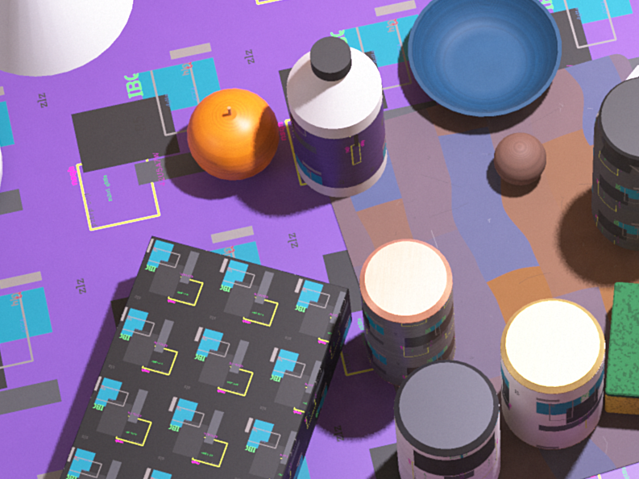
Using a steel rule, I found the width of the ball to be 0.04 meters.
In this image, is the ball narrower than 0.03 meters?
no

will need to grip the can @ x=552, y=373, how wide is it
0.07 meters

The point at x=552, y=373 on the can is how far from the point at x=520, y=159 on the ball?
0.23 meters

